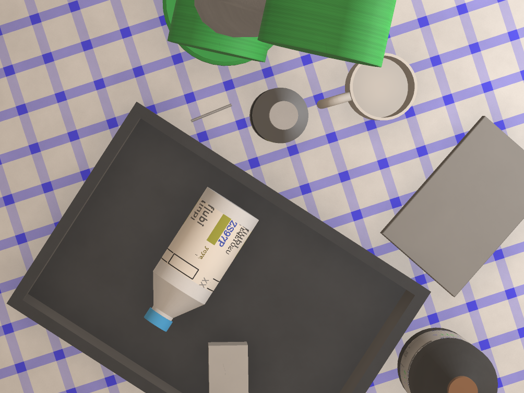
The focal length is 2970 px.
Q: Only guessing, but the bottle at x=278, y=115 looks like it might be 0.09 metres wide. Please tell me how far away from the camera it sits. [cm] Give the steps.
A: Physical span ≈ 6.3 cm
Endpoints: (249, 115), (308, 115)
Span in the image = 308 − 249 = 59 px
Depth = focal length × physical span ÷ span in the image = 2970 × 6.3 ÷ 59 = 317.1 cm
